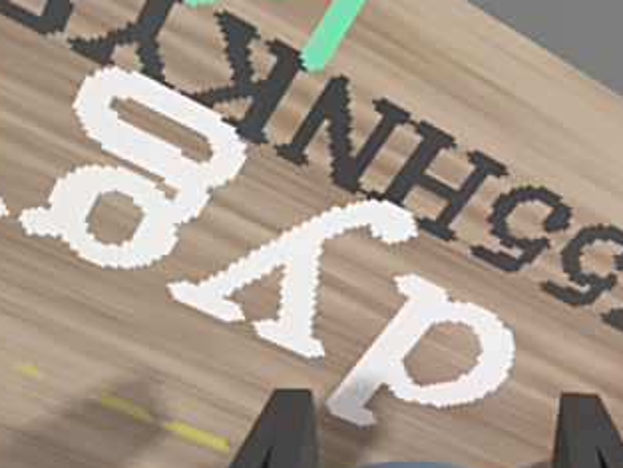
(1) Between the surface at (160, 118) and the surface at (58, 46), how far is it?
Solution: 1.4 centimetres
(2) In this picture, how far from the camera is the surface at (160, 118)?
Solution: 12.5 centimetres
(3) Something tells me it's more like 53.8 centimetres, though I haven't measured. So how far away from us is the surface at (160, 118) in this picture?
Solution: 12.5 centimetres
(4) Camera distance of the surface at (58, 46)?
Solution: 12.1 centimetres
